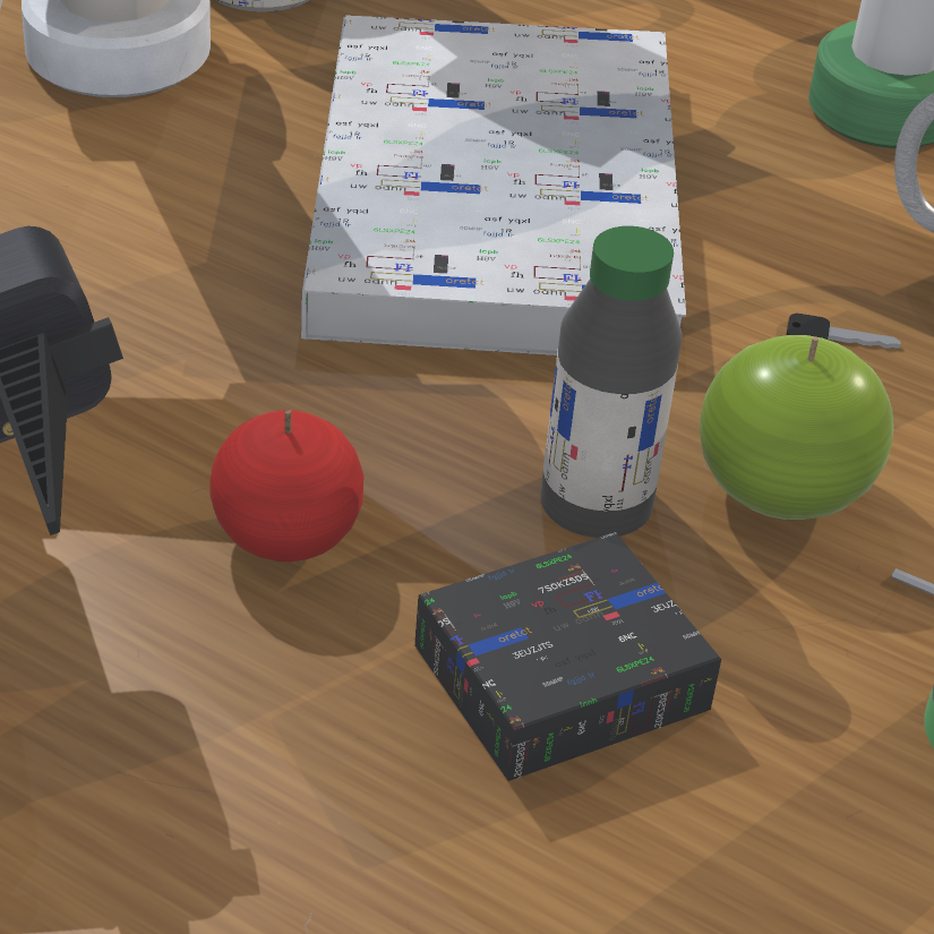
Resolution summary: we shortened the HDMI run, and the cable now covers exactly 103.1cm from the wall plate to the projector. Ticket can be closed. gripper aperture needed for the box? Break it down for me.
Depth ≈ 77.9 cm
Edge pixels: (447, 693), (681, 611)
Span in the image = √((681 - 447)² + (693 - 611)²) = 248 px
Focal length ≈ 2090 px
Actual span = depth × span in the image / focal length = 77.9 × 248 / 2090 = 9.2 cm
